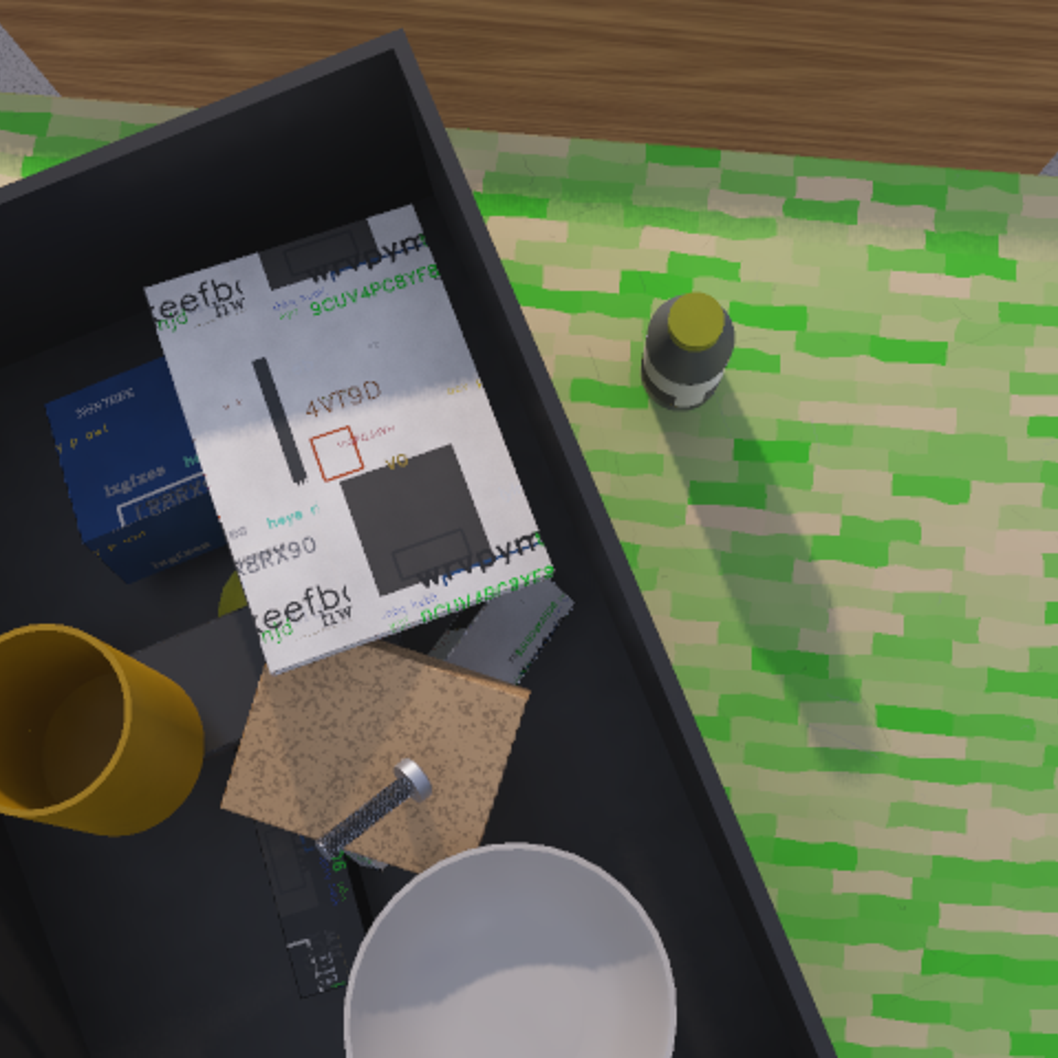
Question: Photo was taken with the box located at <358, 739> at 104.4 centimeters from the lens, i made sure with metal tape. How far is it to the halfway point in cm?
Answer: 52.2

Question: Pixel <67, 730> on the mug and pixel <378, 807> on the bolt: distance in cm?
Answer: 22.9

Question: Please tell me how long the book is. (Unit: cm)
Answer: 28.9

